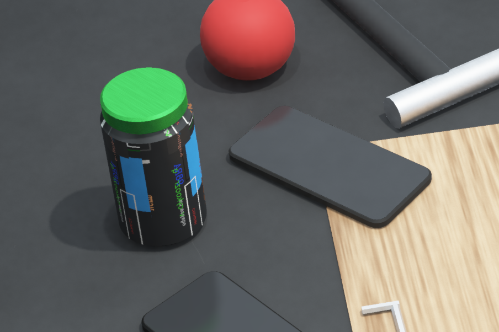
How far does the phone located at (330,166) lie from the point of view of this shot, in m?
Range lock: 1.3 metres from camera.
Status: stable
1.3 metres
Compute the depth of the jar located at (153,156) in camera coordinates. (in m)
1.2 metres
